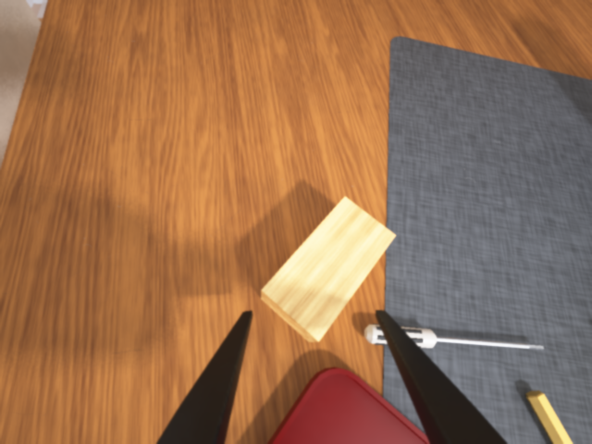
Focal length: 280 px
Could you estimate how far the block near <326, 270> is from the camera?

roughly 154 millimeters

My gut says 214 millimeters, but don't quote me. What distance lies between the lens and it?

roughly 154 millimeters

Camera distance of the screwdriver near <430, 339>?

roughly 164 millimeters

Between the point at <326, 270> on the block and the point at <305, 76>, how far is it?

roughly 191 millimeters

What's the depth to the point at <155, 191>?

roughly 193 millimeters

